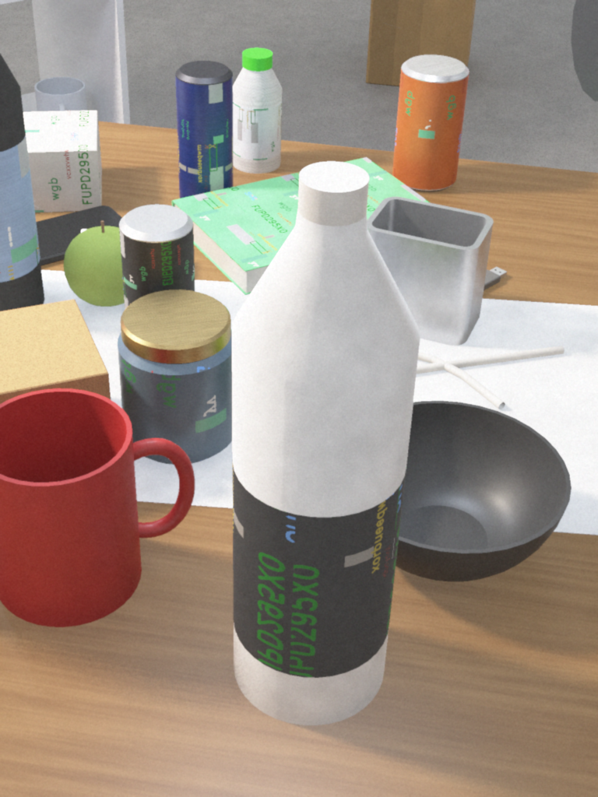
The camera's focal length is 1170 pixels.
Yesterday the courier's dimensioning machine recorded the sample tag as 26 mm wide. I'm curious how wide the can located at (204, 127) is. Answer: The true width of the can located at (204, 127) is 51 mm.
